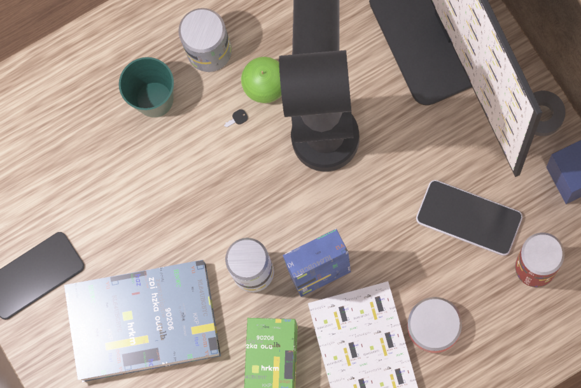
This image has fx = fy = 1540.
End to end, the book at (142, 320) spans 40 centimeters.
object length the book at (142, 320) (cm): 40
